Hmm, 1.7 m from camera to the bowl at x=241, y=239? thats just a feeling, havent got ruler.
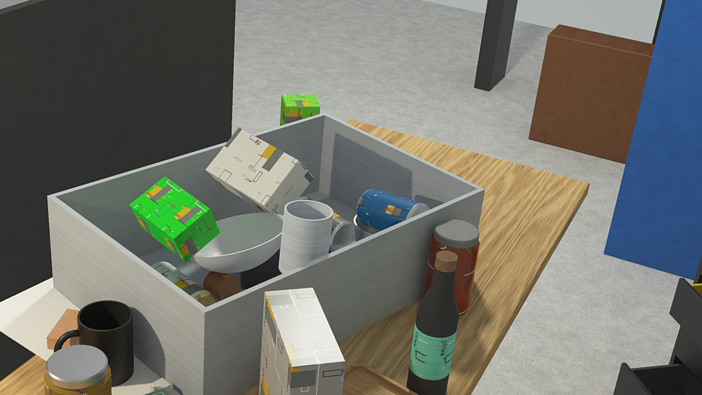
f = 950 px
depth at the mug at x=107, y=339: 1.32 m
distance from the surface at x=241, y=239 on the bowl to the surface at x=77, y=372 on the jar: 0.44 m
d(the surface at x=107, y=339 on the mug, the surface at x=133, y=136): 0.84 m
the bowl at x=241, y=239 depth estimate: 1.6 m
